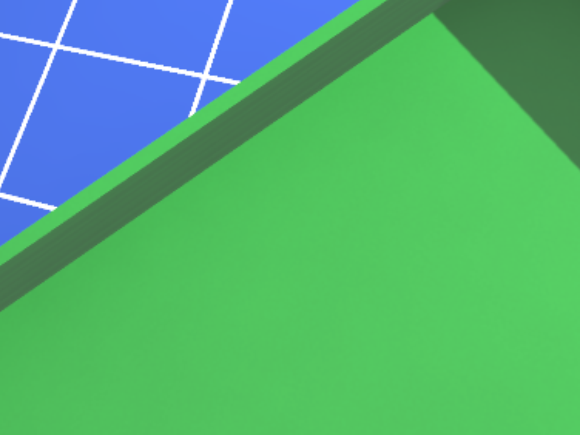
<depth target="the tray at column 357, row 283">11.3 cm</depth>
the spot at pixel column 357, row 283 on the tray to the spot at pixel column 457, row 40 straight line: 4 cm
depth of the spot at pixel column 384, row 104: 12 cm
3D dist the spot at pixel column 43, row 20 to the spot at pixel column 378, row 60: 5.8 cm
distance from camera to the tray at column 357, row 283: 11.3 cm
